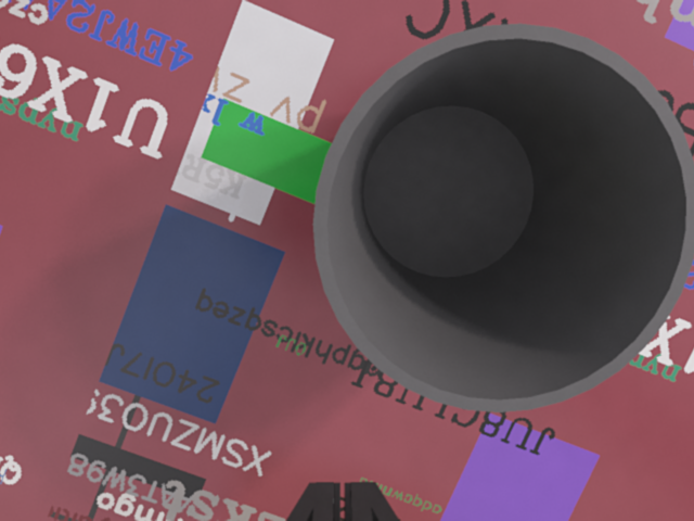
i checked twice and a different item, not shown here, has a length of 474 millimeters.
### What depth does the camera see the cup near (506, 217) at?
The camera is 244 millimeters from the cup near (506, 217).

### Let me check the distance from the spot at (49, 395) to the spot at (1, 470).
31 millimeters or so.

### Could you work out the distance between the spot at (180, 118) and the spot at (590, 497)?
roughly 186 millimeters

